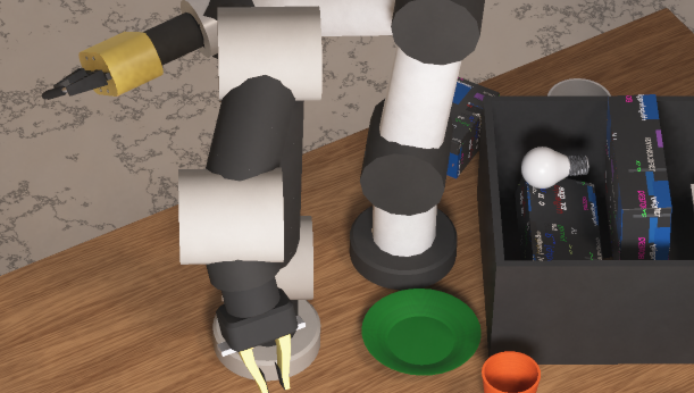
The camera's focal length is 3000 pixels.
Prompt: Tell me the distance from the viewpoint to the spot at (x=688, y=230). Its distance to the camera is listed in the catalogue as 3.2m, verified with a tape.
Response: 3.2m

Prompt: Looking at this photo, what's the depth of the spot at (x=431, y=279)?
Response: Around 3.1m

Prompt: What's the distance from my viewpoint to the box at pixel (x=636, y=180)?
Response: Around 3m

